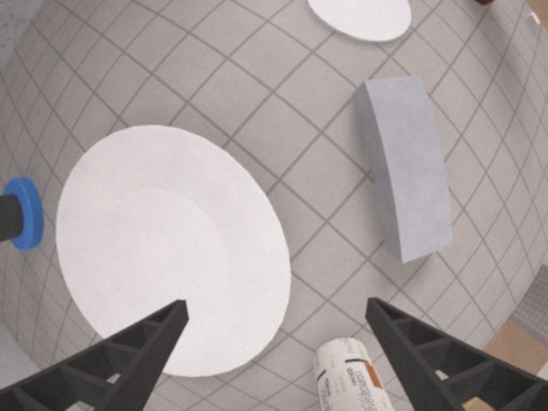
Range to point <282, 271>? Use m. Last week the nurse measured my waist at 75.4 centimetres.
It's 0.168 metres away.
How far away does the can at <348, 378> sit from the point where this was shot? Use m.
Depth: 0.144 metres.
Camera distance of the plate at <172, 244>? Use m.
Around 0.188 metres.
